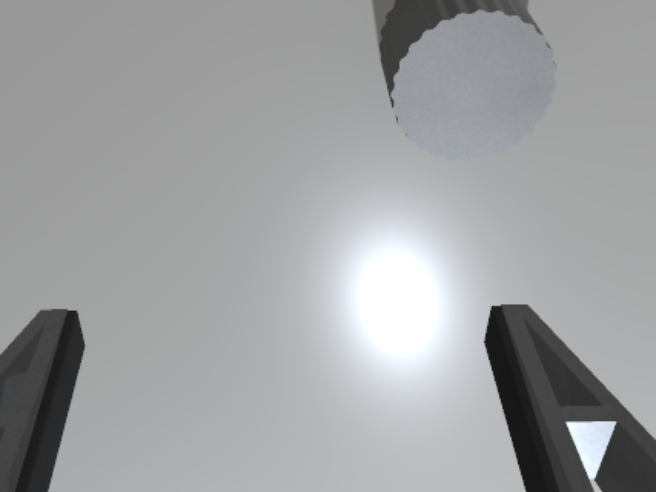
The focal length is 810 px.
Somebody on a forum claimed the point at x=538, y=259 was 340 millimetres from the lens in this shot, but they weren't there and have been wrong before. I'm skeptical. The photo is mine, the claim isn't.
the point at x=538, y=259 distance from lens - 254 millimetres.
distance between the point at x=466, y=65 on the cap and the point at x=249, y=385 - 145 millimetres.
